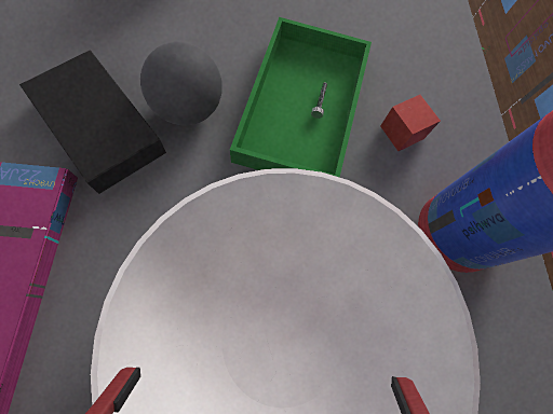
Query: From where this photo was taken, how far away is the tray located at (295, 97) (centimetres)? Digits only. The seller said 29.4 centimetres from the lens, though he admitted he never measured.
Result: 28.3
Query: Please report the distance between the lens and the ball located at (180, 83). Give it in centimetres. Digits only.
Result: 22.3
